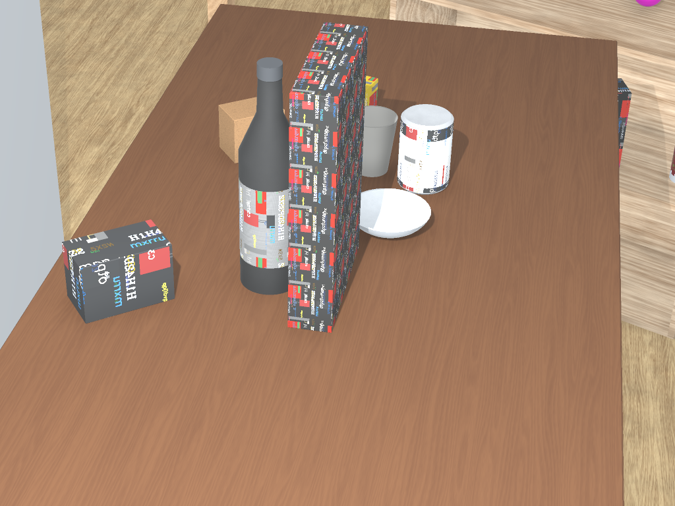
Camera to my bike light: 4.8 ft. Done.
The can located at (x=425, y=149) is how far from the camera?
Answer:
6 ft
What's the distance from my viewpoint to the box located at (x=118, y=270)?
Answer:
5.2 ft
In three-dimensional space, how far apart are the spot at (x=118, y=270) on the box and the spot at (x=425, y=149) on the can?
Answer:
1.6 ft
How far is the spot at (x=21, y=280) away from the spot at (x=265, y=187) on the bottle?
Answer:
3.8 ft
